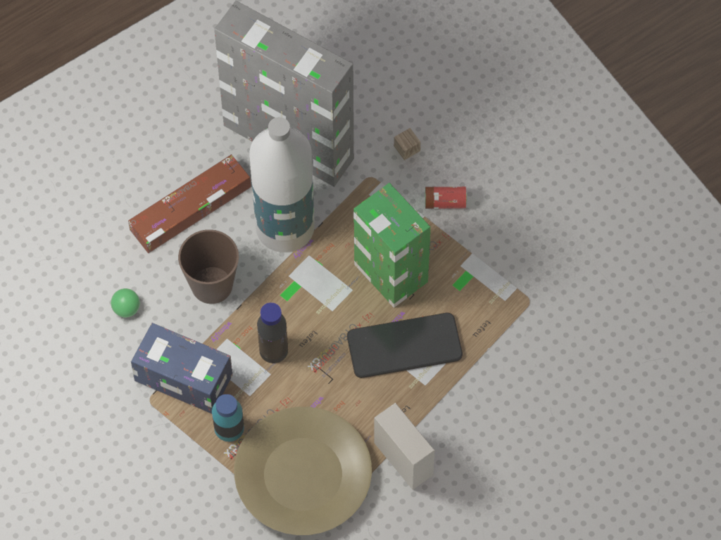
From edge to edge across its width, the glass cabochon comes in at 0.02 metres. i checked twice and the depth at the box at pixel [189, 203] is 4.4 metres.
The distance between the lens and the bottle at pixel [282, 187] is 4.2 metres.
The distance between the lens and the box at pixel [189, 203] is 4.4 metres.
